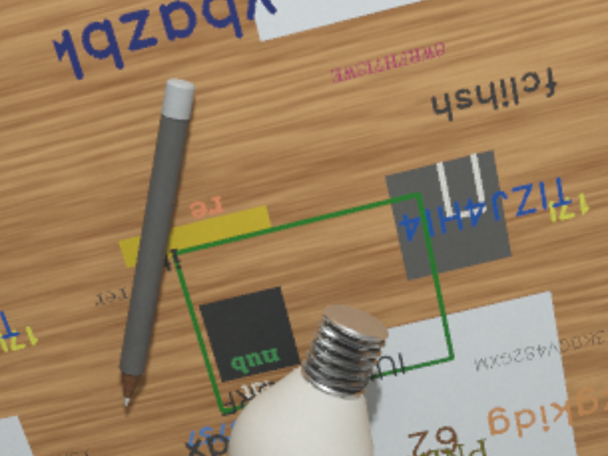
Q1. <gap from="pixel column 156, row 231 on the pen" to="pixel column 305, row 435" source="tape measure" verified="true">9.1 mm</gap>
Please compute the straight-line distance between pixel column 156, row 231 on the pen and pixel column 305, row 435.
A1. It looks closer to 9.1 centimetres, so I'd double-check that 9.1 mm.

